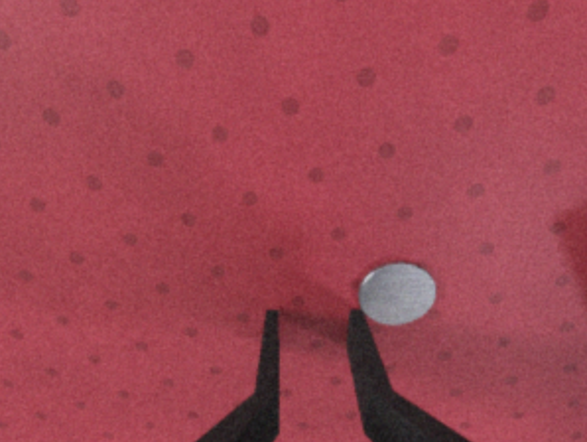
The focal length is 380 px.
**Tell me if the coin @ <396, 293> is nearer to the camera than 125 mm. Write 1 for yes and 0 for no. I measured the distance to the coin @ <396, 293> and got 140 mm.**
0

